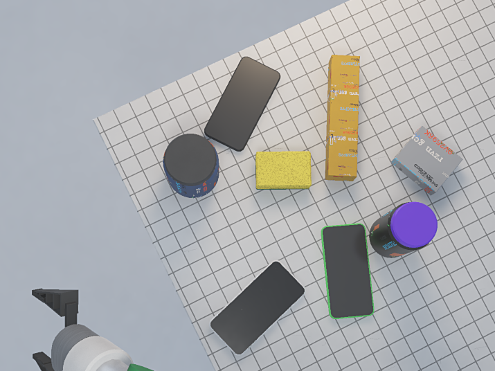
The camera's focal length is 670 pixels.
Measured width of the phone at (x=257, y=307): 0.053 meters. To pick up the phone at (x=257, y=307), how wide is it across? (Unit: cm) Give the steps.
True span ≈ 5.3 cm (given)
So the width is 5.3 cm.
